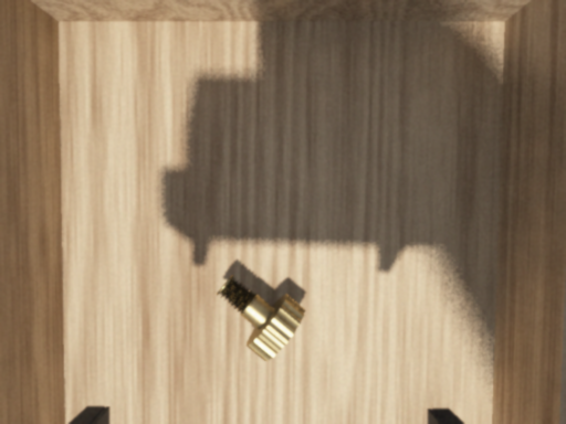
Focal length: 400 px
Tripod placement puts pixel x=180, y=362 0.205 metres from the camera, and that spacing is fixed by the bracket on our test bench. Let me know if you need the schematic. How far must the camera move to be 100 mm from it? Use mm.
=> 105 mm
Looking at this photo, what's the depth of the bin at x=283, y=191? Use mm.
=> 200 mm
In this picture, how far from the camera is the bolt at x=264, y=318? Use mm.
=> 182 mm
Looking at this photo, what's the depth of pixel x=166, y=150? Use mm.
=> 200 mm
